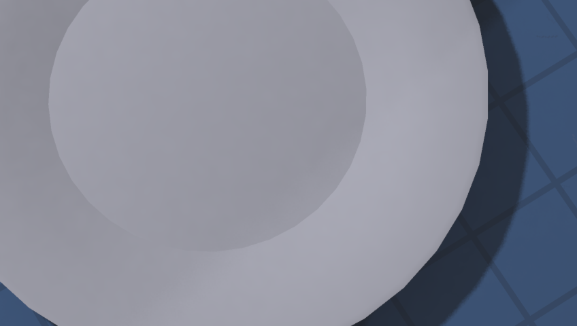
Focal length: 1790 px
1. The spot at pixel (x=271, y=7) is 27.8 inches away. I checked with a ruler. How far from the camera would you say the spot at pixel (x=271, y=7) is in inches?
27.8 inches
